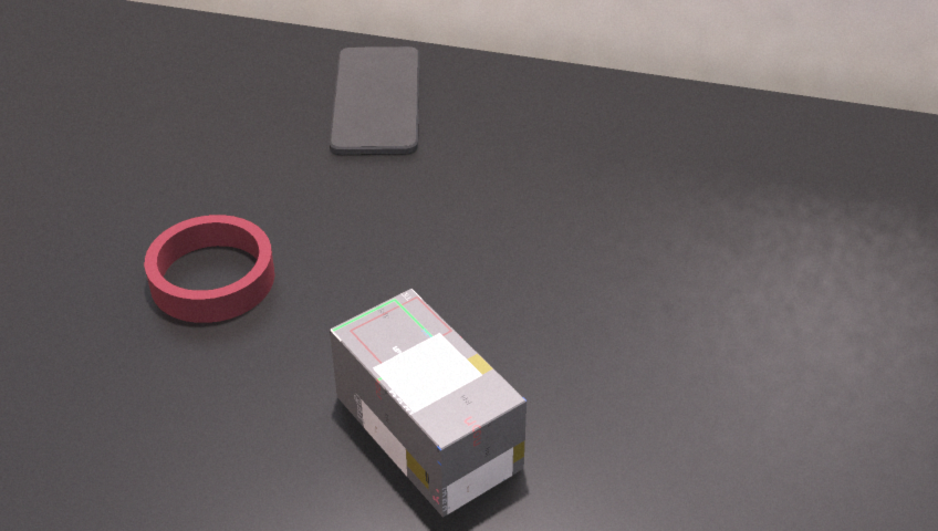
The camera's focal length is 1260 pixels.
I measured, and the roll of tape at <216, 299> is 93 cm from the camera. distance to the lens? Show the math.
Distance from the camera ~ 93.0 cm (given)
So the depth is 93.0 cm.
